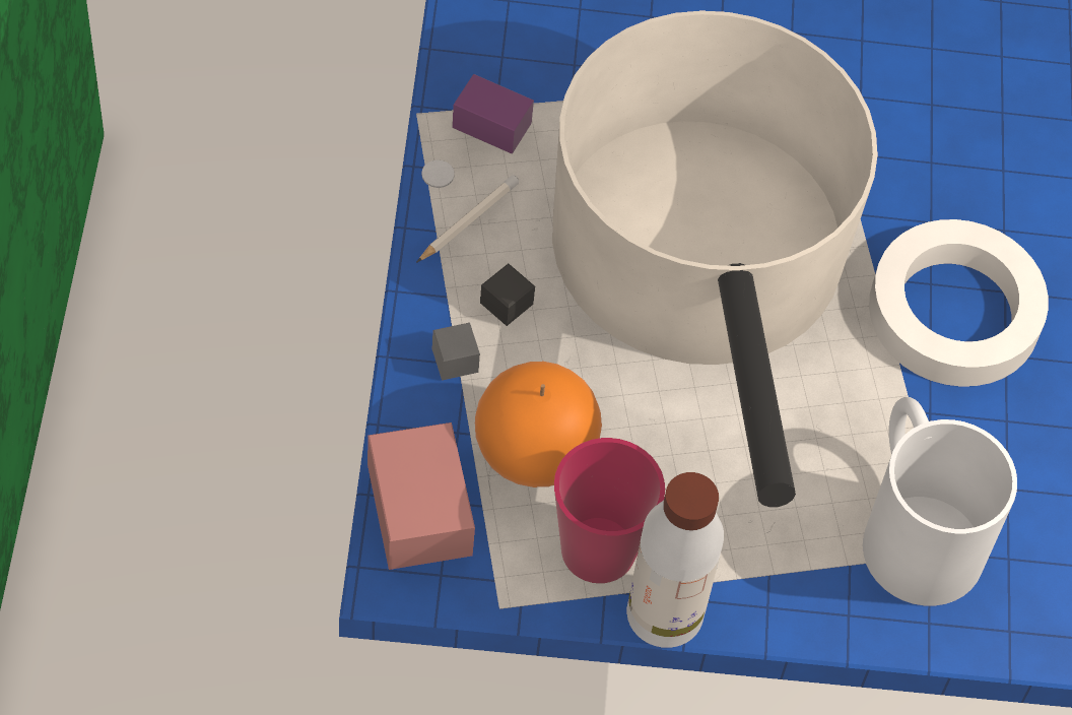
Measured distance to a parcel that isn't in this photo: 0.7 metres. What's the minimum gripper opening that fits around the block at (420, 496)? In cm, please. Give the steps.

Distance ≈ 156.2 cm
Edge pixels: (375, 504), (465, 486)
Size in pixels = √((465 − 375)² + (504 − 486)²) = 92 px
Focal length ≈ 2620 px
Real size = distance × size in pixels ÷ focal length = 156.2 × 92 ÷ 2620 = 5.5 cm
